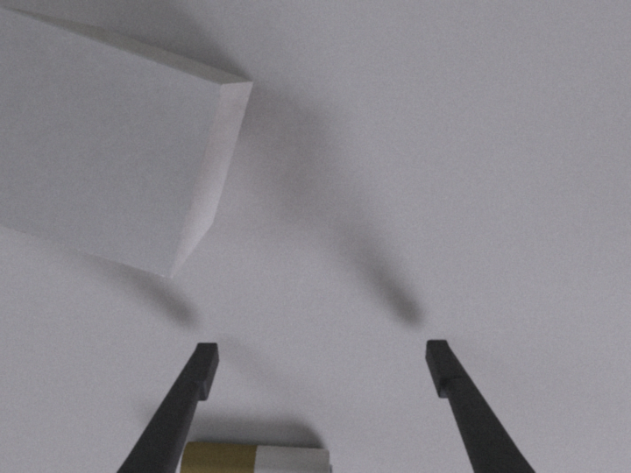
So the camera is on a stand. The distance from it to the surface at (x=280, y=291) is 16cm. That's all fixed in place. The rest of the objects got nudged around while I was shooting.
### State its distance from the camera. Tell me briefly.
The stated value is 16cm.

